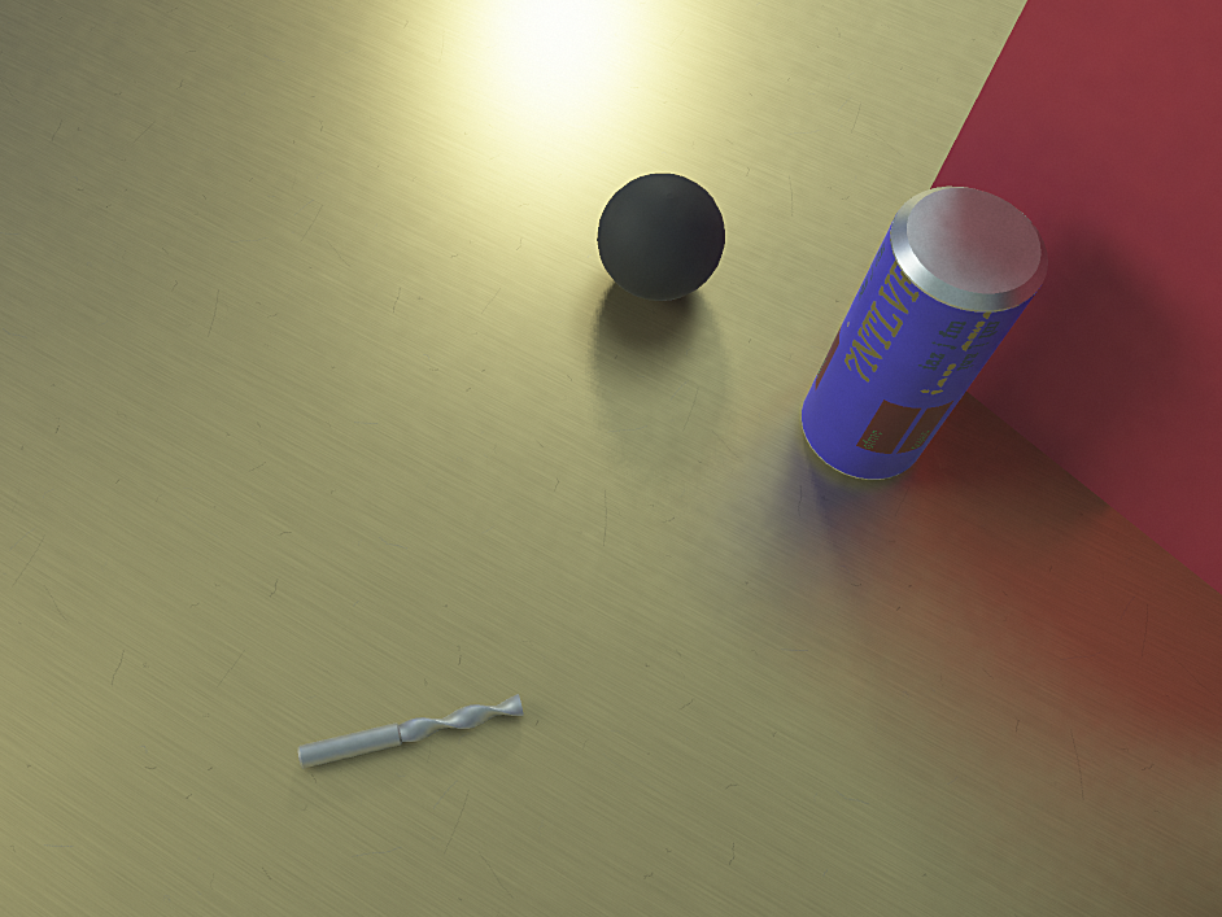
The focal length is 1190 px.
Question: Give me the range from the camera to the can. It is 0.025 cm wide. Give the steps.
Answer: 0.025 cm can't be right, so I'll go by the picture.
Actual span ≈ 5.1 cm
Edge pixels: (859, 291), (976, 375)
Apparent span = √((976 - 859)² + (375 - 291)²) = 144 px
Distance = focal length · actual span / apparent span = 1190 · 5.1 / 144 = 42.1 cm
